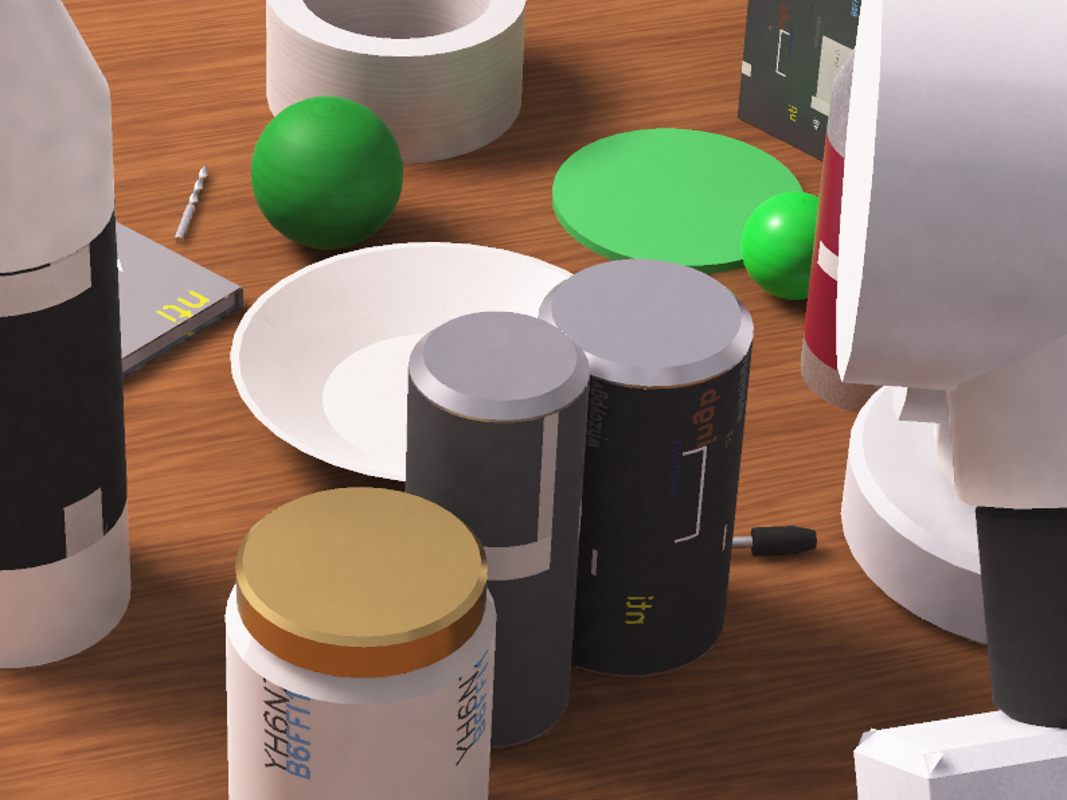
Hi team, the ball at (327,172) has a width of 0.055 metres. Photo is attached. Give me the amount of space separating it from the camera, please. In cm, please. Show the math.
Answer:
Physical size = 5.5 cm, as given
Opposite edges: (251, 172), (402, 172)
Apparent size = 402 − 251 = 151 px
Focal length ≈ 3310 px
Distance from the camera = focal length × physical size / apparent size = 3310 × 5.5 / 151 = 120.6 cm
